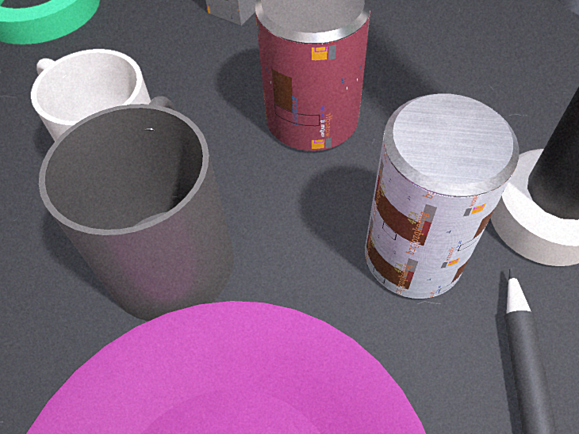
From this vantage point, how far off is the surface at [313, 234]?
37.2 cm
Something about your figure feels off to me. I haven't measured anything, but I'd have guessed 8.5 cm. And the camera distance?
37.2 cm
